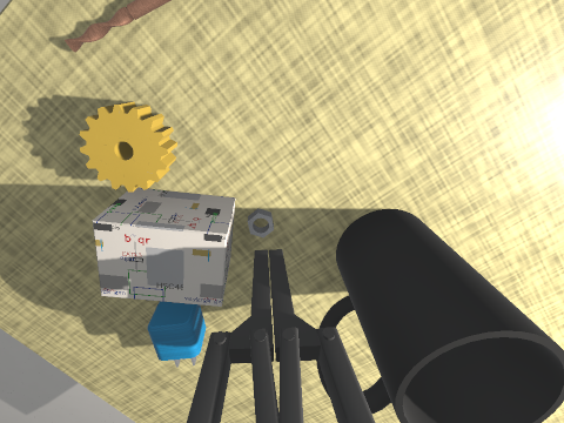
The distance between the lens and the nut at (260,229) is 21 centimeters.
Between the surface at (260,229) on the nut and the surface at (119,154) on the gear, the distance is 10 centimeters.
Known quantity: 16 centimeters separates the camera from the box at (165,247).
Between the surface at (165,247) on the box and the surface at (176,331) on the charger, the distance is 8 centimeters.
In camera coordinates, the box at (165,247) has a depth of 16 centimeters.
